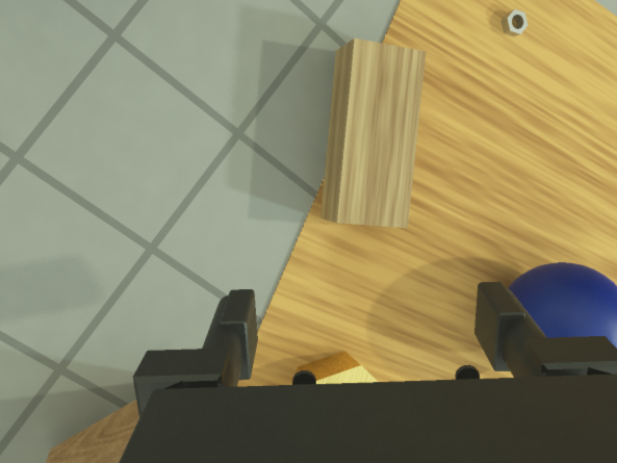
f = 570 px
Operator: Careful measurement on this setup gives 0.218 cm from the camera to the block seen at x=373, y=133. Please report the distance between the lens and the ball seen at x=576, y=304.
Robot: 0.219 m
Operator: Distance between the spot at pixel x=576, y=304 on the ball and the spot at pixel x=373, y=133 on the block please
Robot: 0.105 m
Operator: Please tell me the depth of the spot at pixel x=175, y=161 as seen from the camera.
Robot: 0.222 m
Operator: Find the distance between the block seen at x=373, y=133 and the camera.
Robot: About 0.218 m, going by the photo. Is 0.218 cm a typo?
